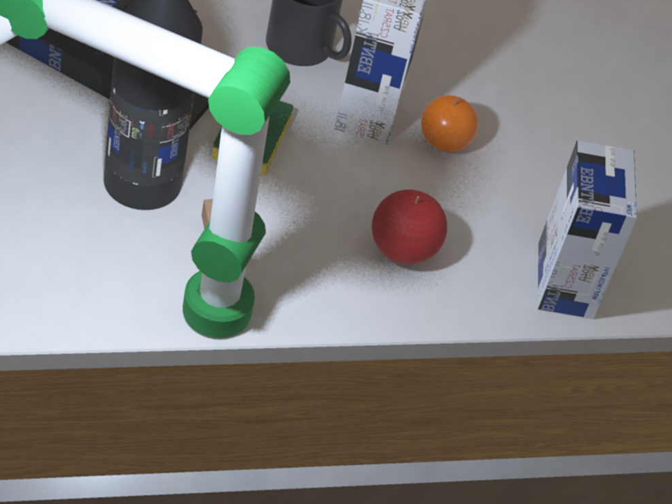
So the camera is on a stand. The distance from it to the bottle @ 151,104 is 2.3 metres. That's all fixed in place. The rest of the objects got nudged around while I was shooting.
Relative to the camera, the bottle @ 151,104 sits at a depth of 2.3 metres.
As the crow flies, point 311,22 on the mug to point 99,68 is 0.33 metres.
